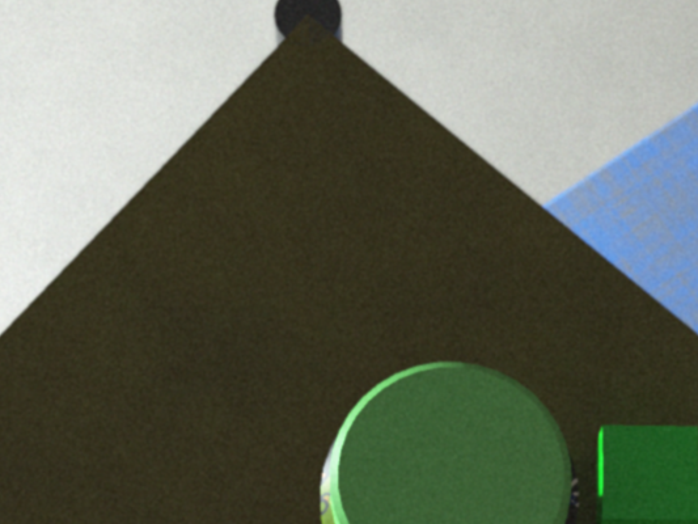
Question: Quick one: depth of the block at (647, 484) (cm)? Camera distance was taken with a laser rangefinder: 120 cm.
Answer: Depth: 120 cm.

